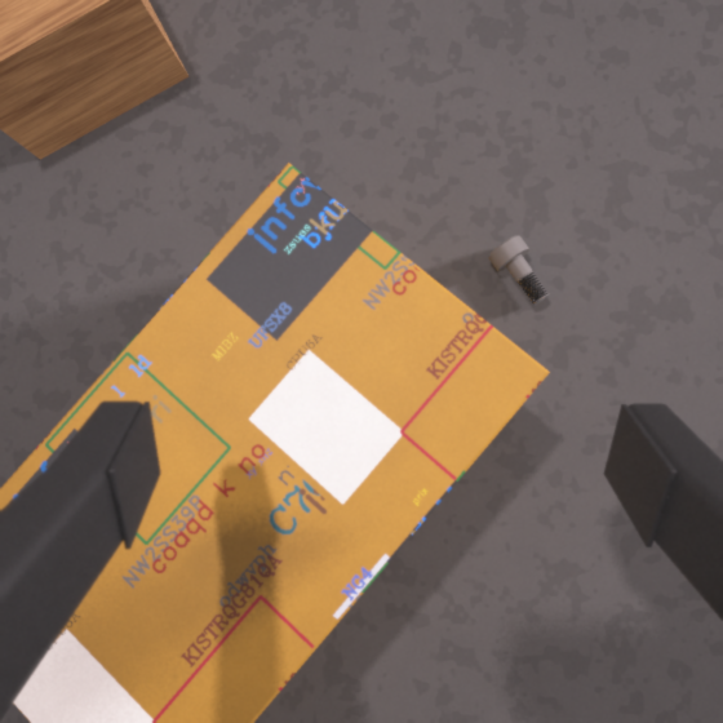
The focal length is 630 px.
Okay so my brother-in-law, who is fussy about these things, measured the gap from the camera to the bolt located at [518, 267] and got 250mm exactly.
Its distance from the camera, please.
No need to estimate: it's 250mm.

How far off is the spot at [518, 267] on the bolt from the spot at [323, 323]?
Straight line: 102mm.

